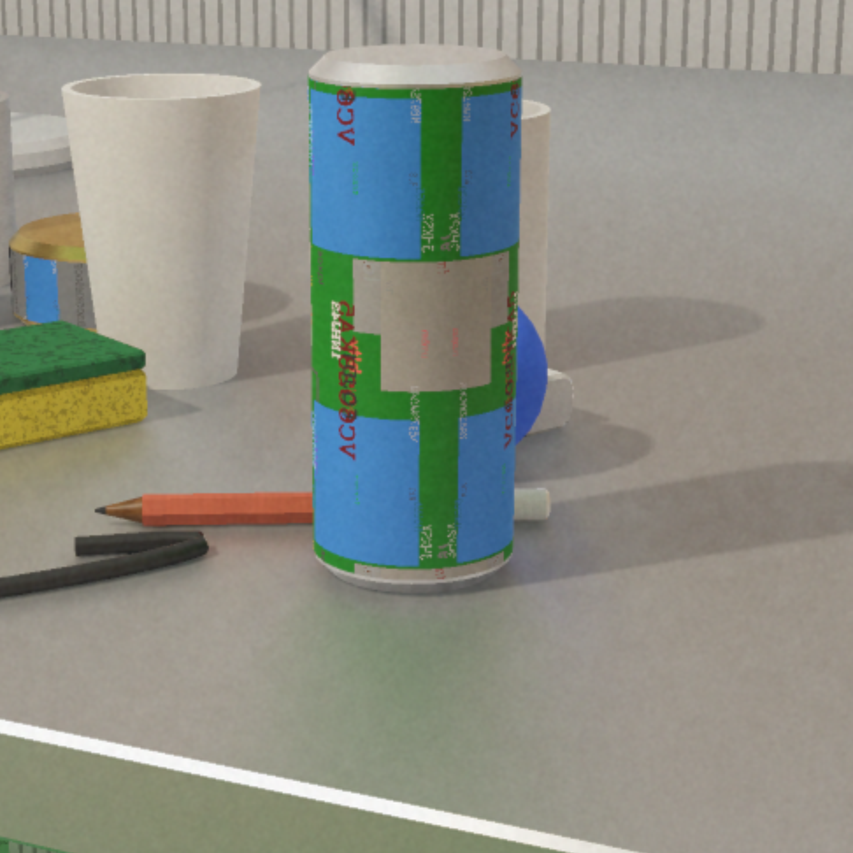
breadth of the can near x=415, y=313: 52 millimetres
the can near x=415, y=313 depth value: 532 millimetres
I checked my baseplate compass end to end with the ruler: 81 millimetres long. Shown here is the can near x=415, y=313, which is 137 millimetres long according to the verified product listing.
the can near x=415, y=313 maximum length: 137 millimetres
